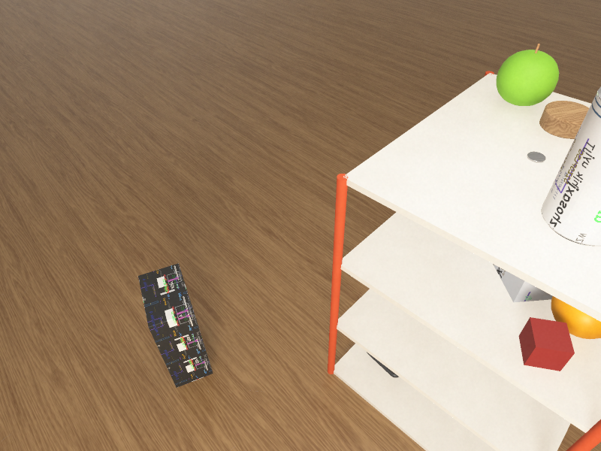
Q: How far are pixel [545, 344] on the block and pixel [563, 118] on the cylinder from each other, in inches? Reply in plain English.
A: Straight-line distance, pixel [545, 344] on the block to pixel [563, 118] on the cylinder: 9.8 inches.
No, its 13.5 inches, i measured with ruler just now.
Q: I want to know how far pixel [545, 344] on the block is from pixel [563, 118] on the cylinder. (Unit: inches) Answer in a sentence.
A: Between pixel [545, 344] on the block and pixel [563, 118] on the cylinder, the distance is 13.5 inches.
